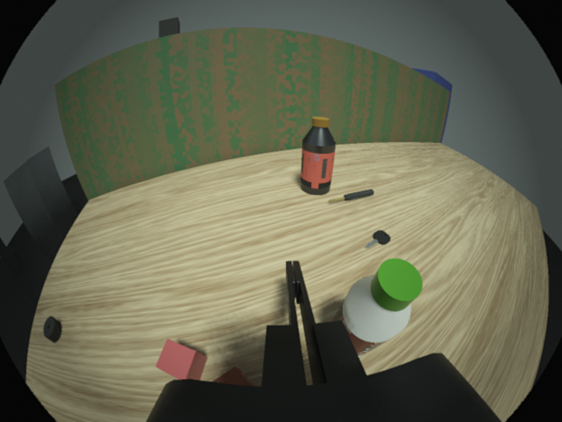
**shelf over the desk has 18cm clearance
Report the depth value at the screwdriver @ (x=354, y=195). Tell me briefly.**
Close to 33.3cm.

